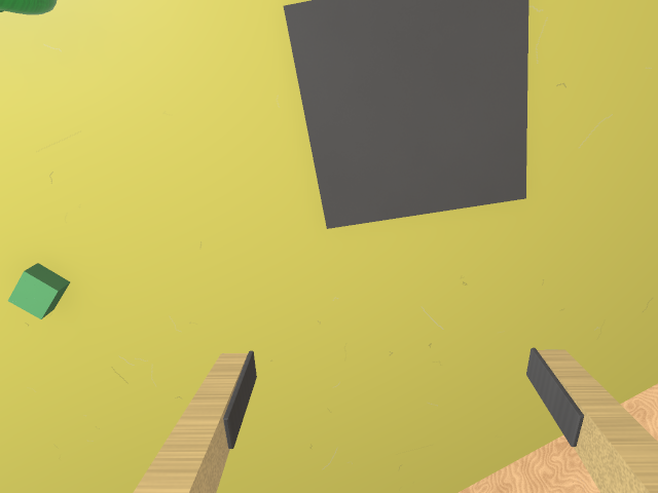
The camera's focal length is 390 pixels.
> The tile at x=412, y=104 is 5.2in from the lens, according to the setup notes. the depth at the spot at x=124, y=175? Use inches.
About 5.9in
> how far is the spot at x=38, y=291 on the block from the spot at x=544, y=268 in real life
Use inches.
About 8in
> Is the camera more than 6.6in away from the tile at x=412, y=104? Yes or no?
No
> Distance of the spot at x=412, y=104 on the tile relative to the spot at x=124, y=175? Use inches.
About 4.2in
